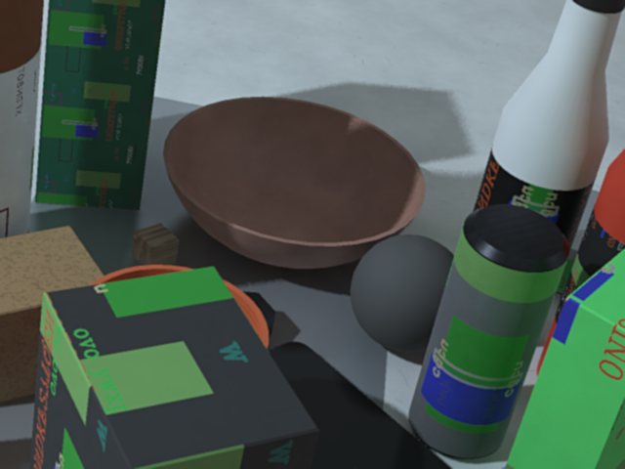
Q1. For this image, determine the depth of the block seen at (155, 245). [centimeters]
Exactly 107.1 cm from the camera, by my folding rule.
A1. 107.1 cm

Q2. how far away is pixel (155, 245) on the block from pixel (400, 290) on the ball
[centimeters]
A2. 20.3 cm

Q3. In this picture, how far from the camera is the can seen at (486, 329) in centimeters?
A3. 89.9 cm

